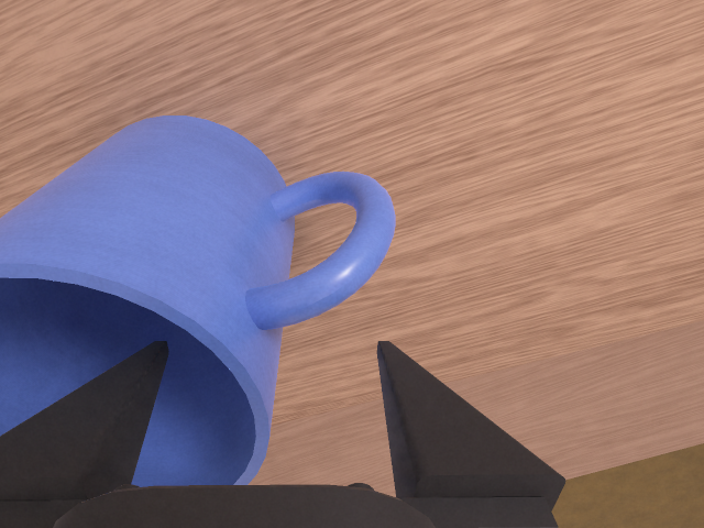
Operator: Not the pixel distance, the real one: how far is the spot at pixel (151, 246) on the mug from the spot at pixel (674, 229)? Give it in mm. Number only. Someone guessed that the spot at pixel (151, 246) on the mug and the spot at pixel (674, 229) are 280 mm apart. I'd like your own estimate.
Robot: 199
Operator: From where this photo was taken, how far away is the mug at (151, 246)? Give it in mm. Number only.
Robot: 87
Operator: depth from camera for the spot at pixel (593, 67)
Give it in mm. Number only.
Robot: 156
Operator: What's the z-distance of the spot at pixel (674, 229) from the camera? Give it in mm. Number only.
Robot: 191
